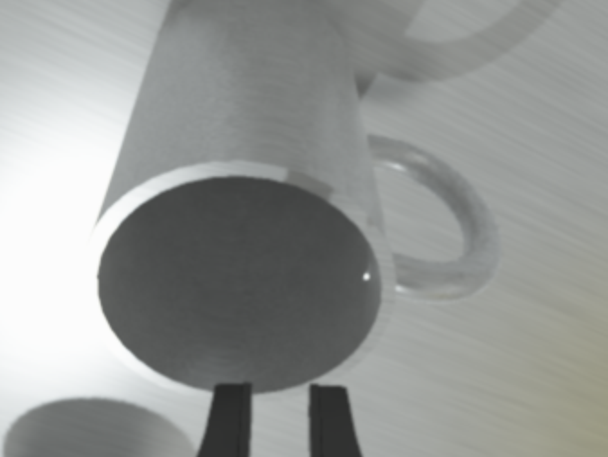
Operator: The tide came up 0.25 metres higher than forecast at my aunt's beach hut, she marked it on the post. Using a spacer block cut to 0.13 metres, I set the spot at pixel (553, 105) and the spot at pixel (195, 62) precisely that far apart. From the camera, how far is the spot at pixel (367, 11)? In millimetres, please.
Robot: 230 mm.
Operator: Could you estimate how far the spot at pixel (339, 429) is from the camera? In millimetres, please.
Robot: 124 mm.
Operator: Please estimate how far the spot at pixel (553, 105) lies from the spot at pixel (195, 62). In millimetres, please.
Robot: 130 mm.
